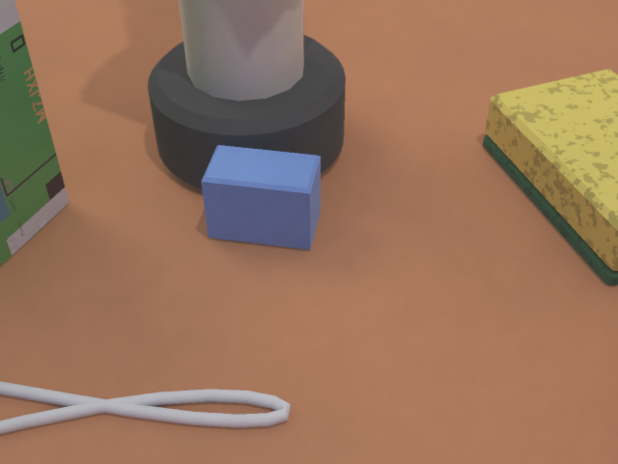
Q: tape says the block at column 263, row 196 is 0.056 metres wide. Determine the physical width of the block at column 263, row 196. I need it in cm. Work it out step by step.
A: Physical size = 5.6 cm (from the question)
Answer: 5.6 cm
